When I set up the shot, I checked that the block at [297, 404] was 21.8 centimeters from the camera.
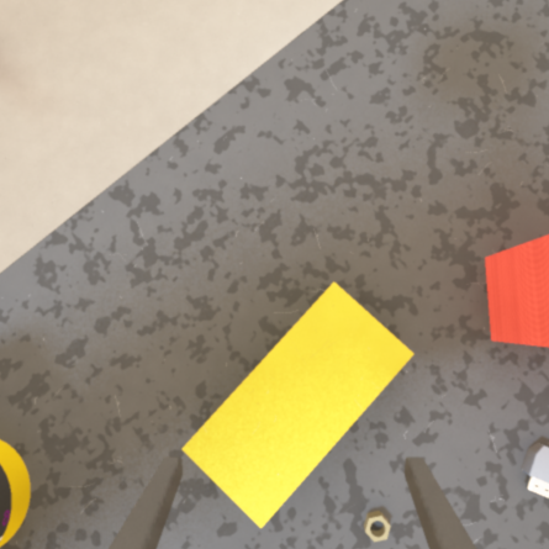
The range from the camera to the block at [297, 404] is 21.8 centimeters.
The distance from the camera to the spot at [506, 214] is 25.2 centimeters.
